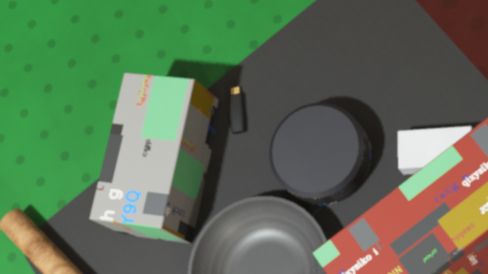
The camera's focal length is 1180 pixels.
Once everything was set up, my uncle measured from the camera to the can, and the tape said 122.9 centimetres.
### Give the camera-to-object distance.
122.9 centimetres

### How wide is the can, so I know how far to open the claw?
around 10.7 centimetres

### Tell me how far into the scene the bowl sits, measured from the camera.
around 124.1 centimetres

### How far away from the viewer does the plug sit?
around 130.4 centimetres

